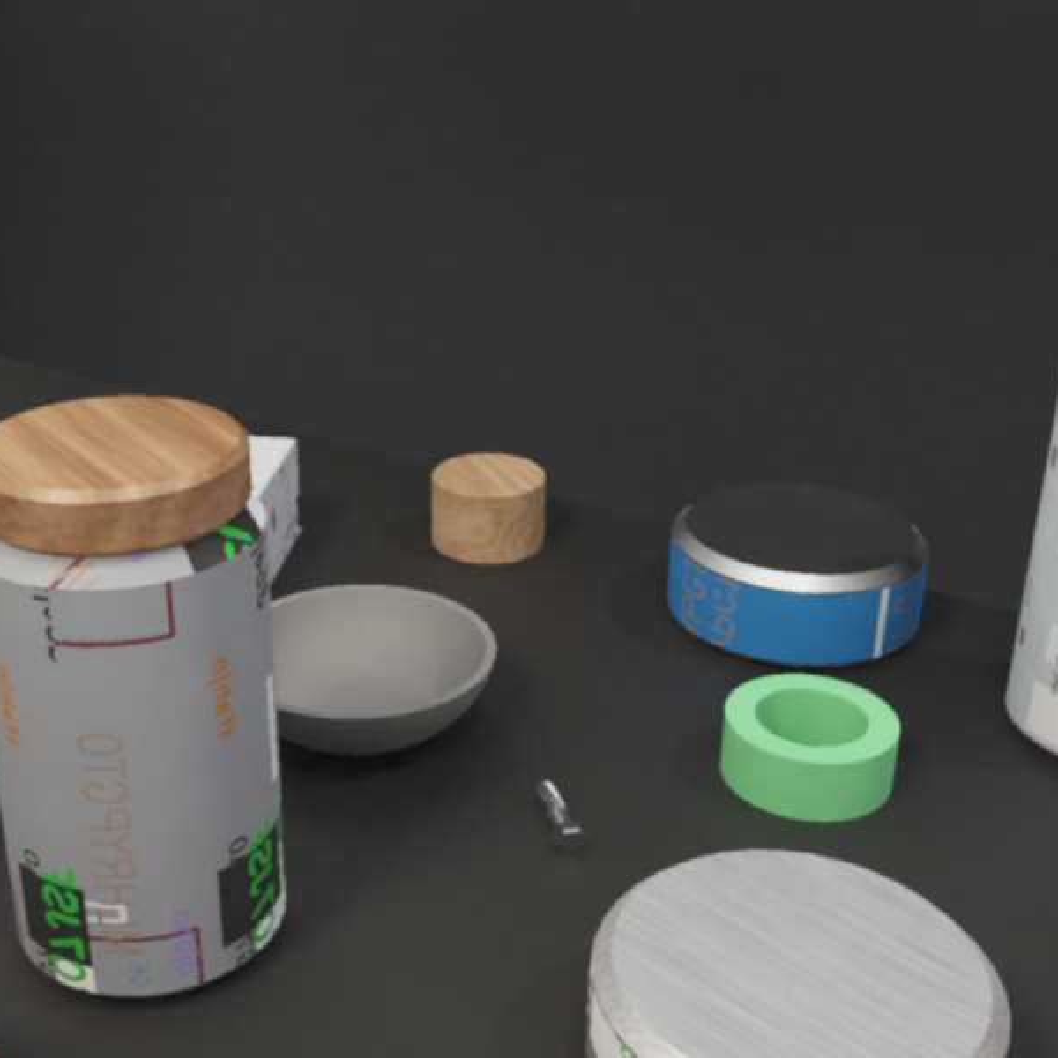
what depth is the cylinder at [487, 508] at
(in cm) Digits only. 56
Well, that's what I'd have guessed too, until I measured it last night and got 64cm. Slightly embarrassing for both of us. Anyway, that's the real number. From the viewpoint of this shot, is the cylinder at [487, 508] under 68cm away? yep
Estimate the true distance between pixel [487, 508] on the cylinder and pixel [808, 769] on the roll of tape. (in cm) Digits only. 21
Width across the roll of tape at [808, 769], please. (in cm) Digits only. 5
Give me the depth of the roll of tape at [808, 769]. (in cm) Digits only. 47
